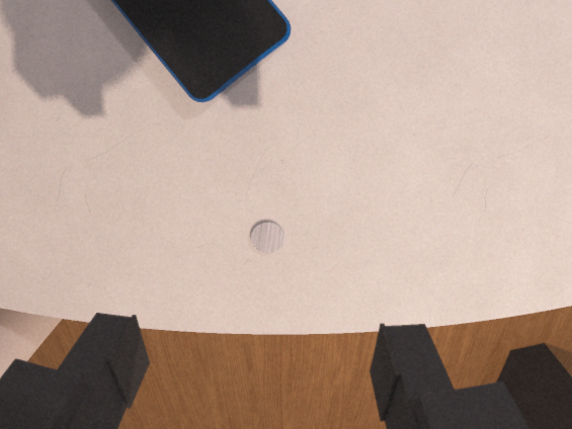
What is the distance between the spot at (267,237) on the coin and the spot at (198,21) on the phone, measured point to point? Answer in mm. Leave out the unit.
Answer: 132
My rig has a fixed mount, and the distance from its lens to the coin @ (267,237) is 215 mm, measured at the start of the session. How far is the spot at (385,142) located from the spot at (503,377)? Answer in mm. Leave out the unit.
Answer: 1524
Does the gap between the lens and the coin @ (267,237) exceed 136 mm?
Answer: yes
